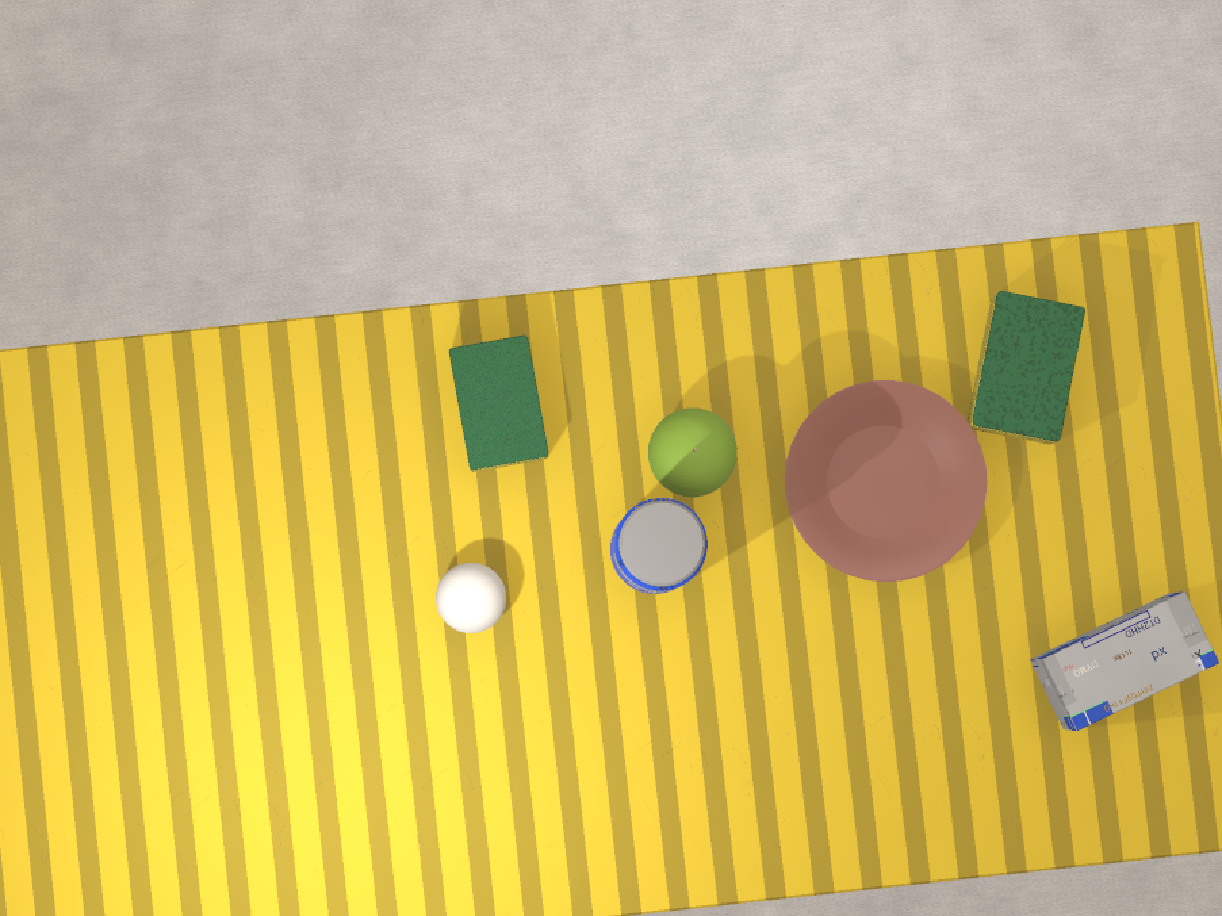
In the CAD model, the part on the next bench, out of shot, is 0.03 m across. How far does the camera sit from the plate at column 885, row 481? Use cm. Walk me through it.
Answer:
True size: about 16.1 cm
Edges: (785, 481), (985, 481)
Size in the image = 985 - 785 = 200 px
Focal length: about 3500 px
Depth = focal length * true size / size in the image = 3500 * 16.1 / 200 = 281.8 cm
